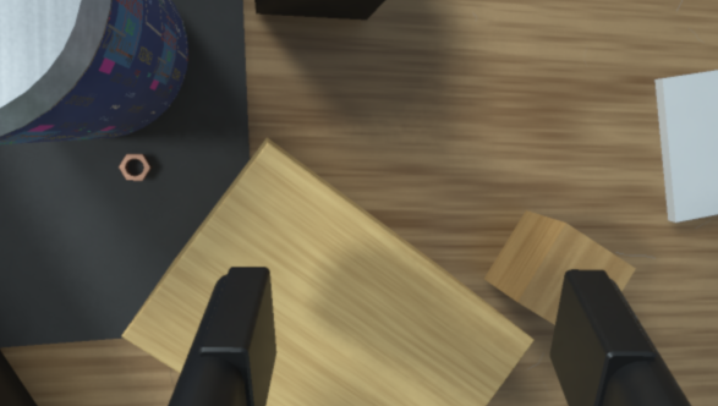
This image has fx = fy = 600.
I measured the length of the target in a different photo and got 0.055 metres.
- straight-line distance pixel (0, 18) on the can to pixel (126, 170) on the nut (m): 0.124
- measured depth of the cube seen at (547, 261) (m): 0.224
